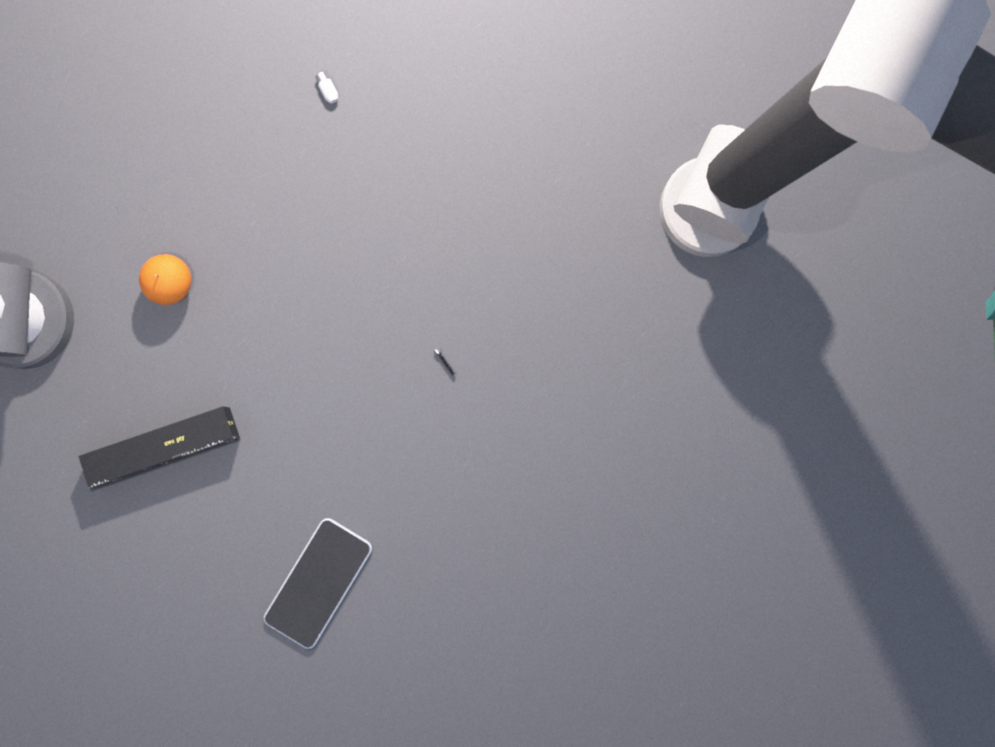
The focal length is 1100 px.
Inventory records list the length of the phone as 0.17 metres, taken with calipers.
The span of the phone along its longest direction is 0.17 metres.
